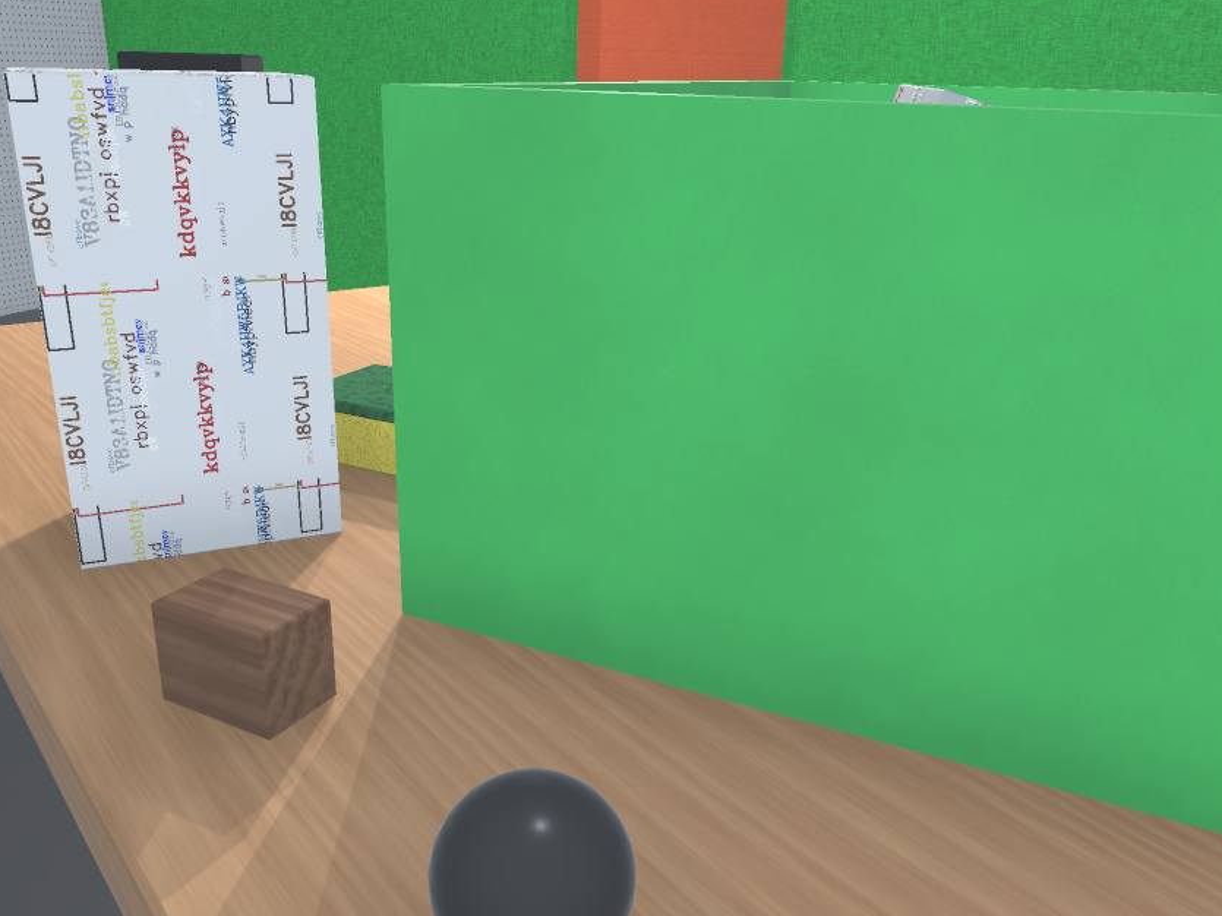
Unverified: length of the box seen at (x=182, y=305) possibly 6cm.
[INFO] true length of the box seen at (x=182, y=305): 17cm.
